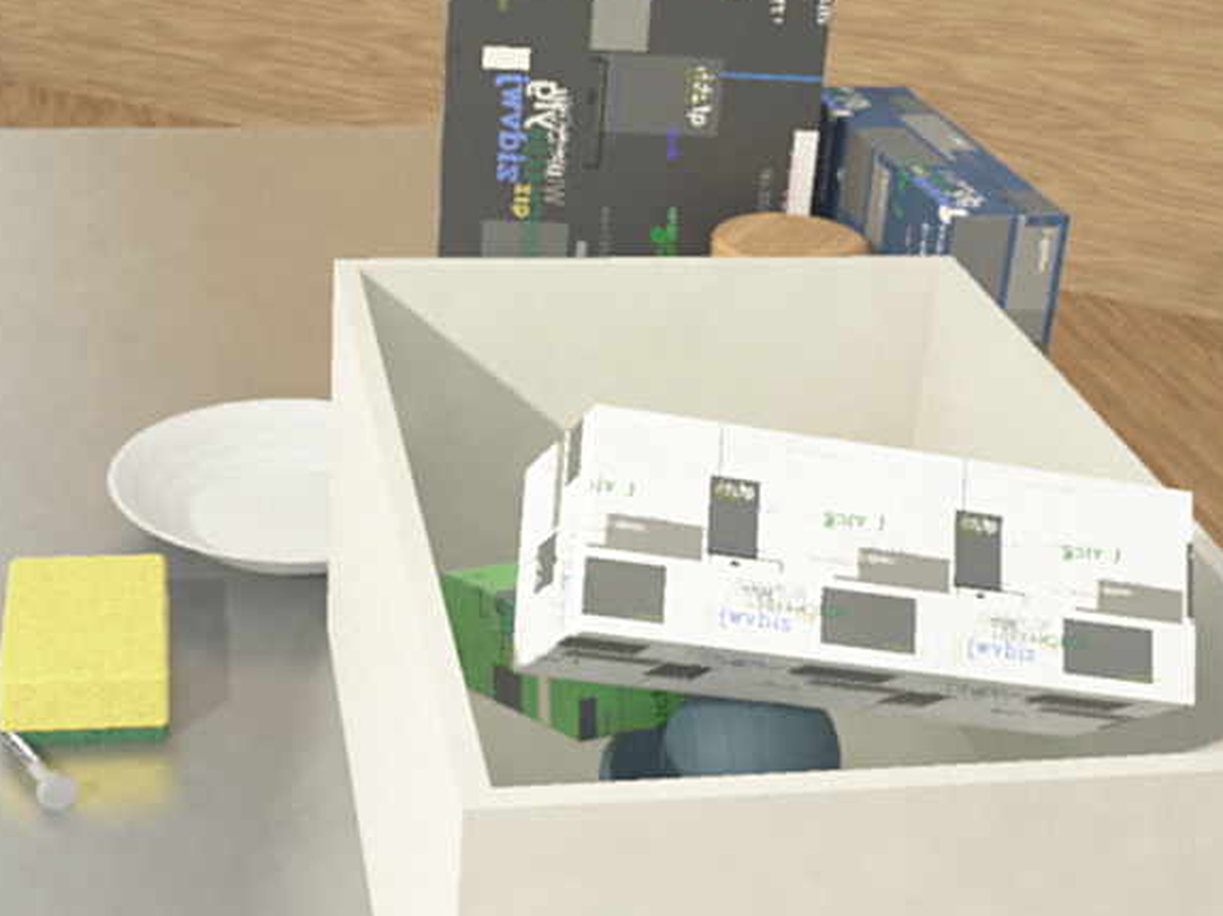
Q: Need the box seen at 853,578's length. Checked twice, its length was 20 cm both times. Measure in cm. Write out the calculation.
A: Actual size = 20.0 cm (from the question)
No estimate is needed, so the answer is 20.0 cm.
